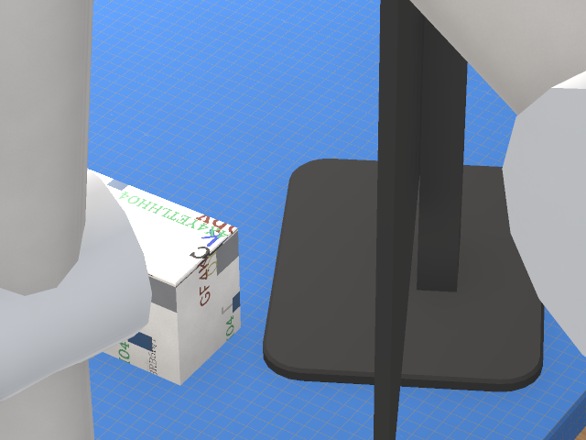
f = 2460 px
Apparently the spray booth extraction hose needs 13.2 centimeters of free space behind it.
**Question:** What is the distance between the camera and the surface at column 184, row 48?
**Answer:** 177 centimeters

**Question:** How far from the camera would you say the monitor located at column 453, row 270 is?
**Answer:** 151.8 centimeters

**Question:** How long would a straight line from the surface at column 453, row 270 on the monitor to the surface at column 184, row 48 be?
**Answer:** 34.5 centimeters

